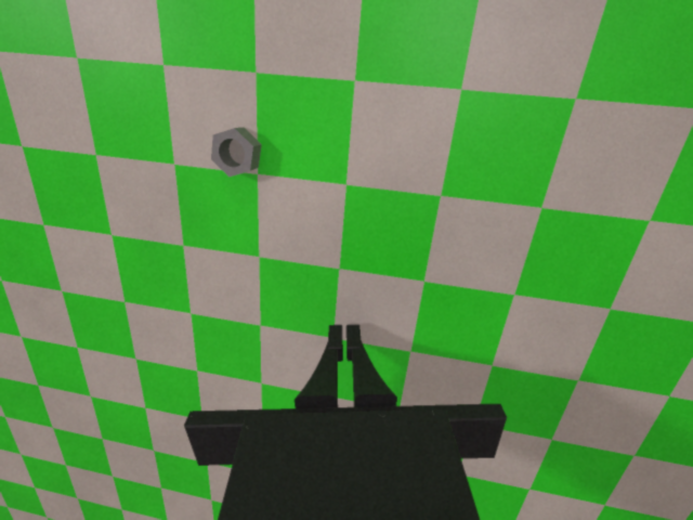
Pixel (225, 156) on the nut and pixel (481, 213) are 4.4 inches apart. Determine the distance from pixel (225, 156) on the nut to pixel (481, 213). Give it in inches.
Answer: 4.4
